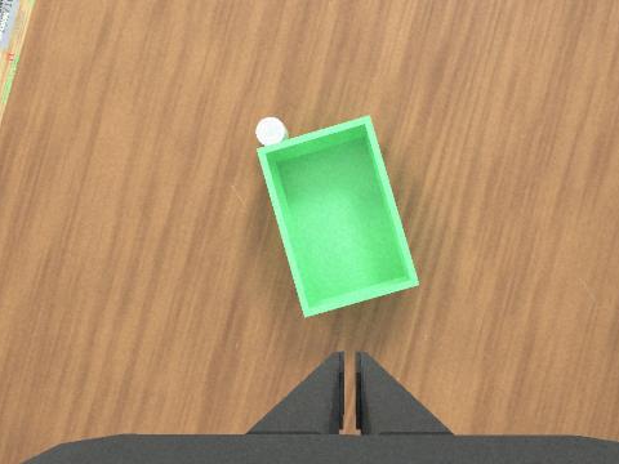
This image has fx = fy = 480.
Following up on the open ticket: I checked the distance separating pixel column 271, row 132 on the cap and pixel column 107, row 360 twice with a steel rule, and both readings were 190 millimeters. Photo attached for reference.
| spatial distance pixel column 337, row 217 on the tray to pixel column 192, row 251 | 101 millimeters |
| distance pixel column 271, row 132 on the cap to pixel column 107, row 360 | 190 millimeters |
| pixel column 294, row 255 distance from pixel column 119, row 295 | 133 millimeters |
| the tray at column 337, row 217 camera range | 317 millimeters |
